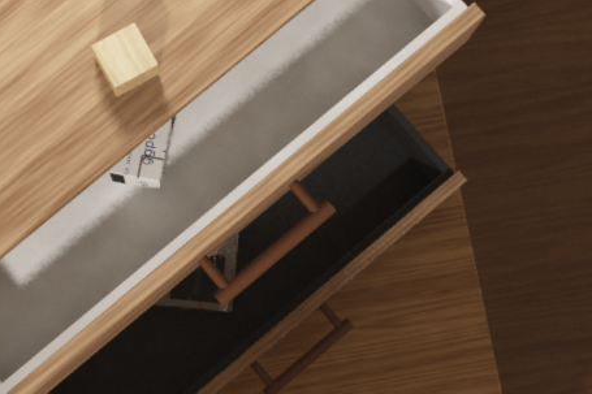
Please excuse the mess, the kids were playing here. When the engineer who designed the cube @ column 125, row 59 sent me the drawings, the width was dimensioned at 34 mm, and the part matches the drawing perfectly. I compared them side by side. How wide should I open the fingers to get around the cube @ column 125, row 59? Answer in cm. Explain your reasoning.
Physical span = 3.4 cm (your figure)
There's nothing to calculate: the width is 3.4 cm.
